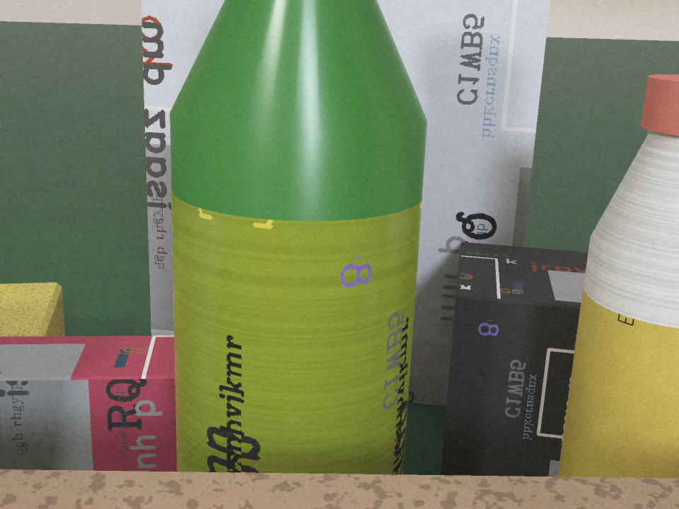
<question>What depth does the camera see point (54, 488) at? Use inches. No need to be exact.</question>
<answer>6 inches</answer>
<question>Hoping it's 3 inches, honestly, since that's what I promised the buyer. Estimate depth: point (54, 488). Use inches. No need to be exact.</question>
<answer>6 inches</answer>
